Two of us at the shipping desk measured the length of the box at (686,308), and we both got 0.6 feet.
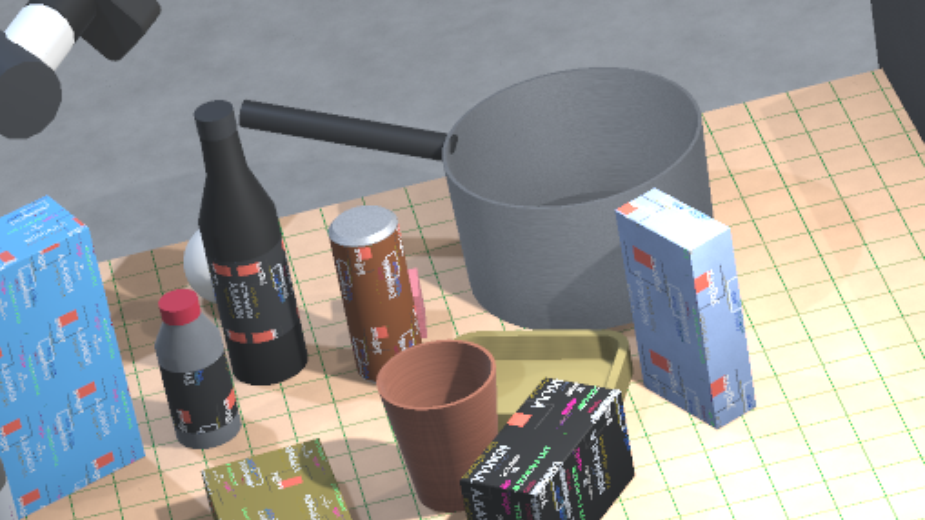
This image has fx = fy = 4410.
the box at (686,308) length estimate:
0.6 feet
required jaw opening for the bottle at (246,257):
0.2 feet
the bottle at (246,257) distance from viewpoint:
11.6 feet
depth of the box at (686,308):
11.1 feet
